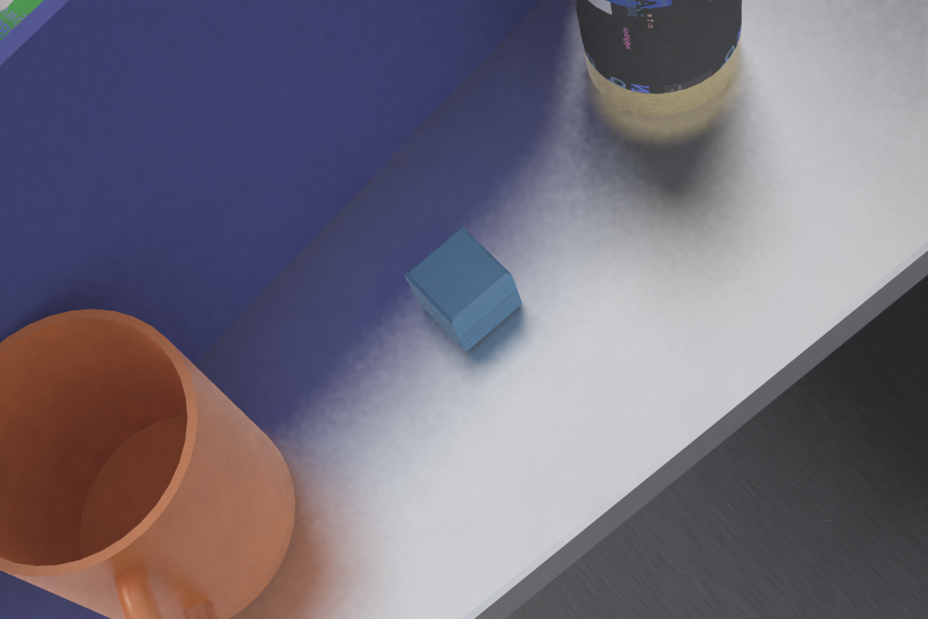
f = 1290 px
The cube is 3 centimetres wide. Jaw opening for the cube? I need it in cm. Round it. 3 centimetres wide.
